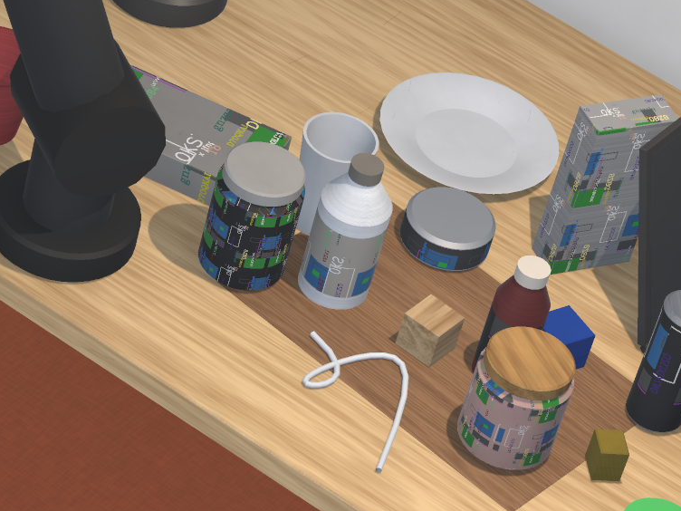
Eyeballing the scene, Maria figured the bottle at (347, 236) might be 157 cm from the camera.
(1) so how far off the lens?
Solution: approximately 309 cm
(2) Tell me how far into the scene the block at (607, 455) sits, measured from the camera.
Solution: approximately 304 cm
